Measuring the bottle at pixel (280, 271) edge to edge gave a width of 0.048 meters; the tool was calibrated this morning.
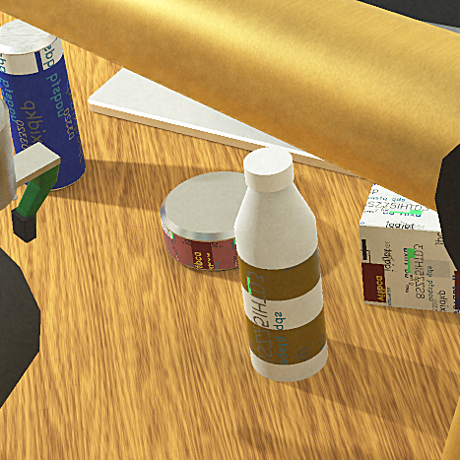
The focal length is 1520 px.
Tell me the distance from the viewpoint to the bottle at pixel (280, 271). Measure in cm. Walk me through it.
True span ≈ 4.8 cm (from the question)
Edge pixels: (239, 268), (319, 260)
Apparent span = √((319 - 239)² + (268 - 260)²) = 80 px
Distance from the camera = focal length × true span / apparent span = 1520 × 4.8 / 80 = 91.2 cm
